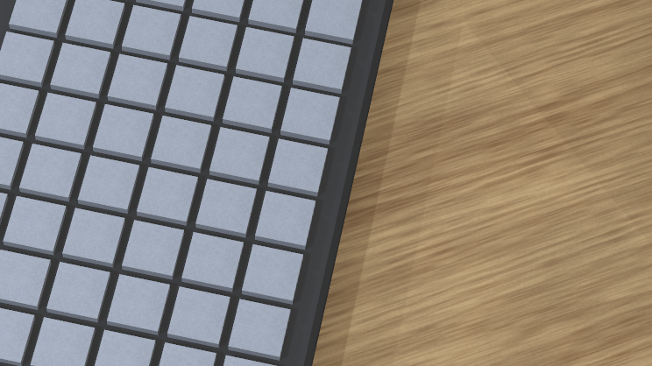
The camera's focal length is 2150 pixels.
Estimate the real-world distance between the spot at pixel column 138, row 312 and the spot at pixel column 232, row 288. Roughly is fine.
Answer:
Between the spot at pixel column 138, row 312 and the spot at pixel column 232, row 288, the distance is 3cm.
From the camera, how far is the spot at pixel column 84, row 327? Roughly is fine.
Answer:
Relative to the camera, the spot at pixel column 84, row 327 sits at a depth of 66cm.
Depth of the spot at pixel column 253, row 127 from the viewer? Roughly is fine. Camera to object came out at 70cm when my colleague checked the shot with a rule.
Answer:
The depth of the spot at pixel column 253, row 127 is 70cm.
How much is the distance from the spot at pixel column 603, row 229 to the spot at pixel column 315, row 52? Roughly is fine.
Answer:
The straight-line distance between the spot at pixel column 603, row 229 and the spot at pixel column 315, row 52 is 11cm.
